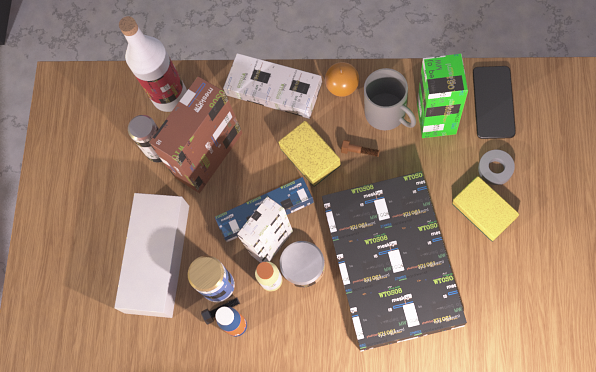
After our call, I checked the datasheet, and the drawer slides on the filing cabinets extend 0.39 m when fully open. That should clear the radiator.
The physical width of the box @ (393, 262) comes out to 0.2 m.
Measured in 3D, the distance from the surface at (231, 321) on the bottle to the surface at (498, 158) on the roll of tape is 0.61 m.
